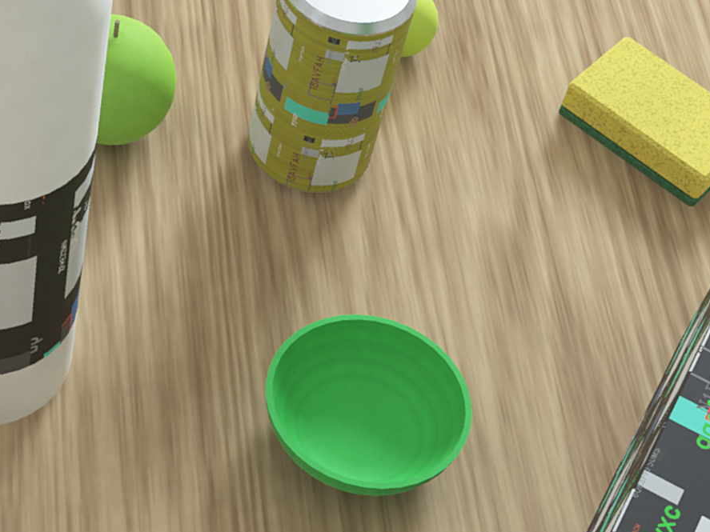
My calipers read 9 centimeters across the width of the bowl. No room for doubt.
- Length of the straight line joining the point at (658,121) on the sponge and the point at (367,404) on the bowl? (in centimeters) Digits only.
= 23.7
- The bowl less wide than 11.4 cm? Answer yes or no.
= yes
